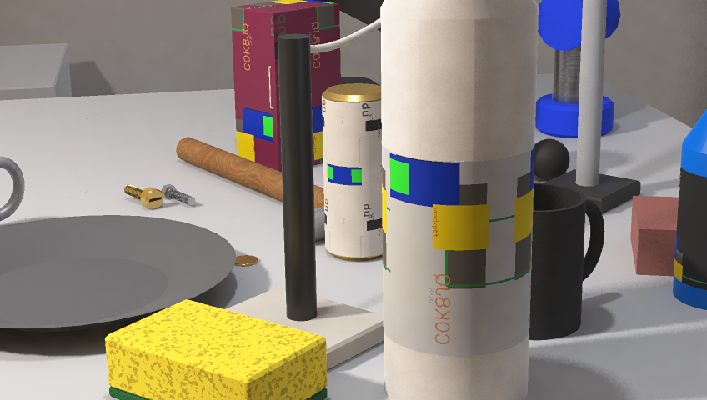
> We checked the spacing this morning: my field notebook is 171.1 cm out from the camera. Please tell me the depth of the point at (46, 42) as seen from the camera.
around 375.6 cm
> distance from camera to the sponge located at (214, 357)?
around 71.1 cm
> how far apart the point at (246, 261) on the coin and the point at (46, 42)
around 294.8 cm
